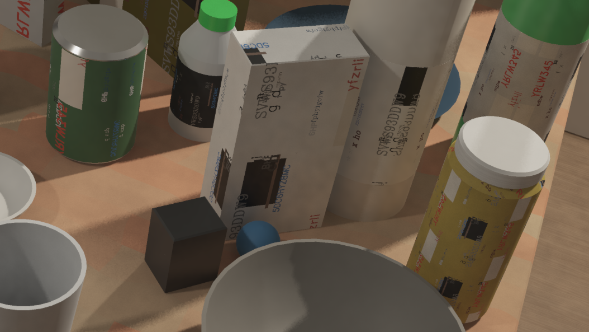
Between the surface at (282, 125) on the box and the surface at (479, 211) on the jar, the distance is 0.154 m.
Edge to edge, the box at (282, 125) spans 0.1 m.
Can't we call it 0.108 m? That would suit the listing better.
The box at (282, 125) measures 0.1 m across.
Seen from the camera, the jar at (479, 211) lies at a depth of 0.796 m.
